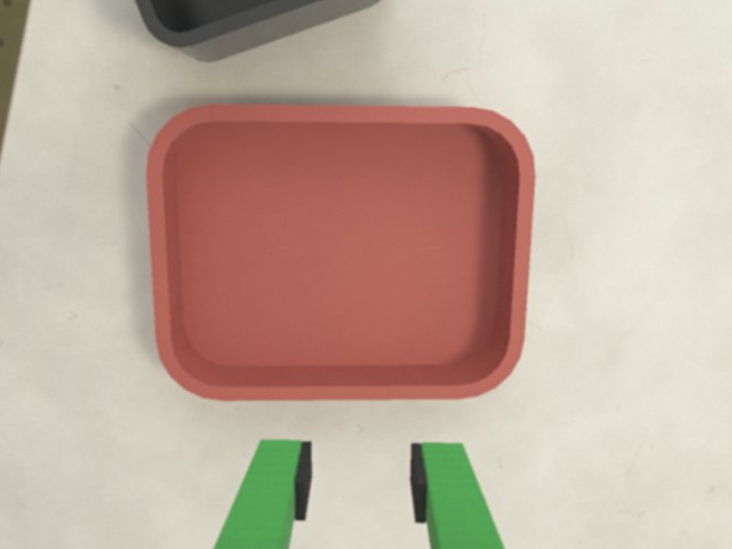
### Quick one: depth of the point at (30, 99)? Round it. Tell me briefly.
The distance between the lens and the point at (30, 99) is 13 inches.

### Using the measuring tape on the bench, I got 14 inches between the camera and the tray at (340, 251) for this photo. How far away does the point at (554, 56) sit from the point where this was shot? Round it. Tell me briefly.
The point at (554, 56) has a depth from the camera of 14 inches.

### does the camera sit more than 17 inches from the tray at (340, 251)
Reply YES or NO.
NO.

